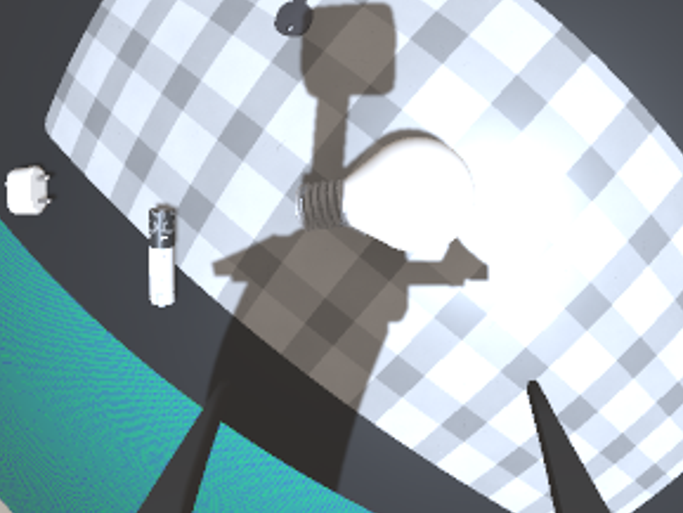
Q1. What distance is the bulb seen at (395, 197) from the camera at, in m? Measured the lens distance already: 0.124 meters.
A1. 0.124 meters

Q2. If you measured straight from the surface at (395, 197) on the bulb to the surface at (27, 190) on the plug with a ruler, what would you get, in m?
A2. 0.219 meters

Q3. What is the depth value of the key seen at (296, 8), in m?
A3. 0.151 meters

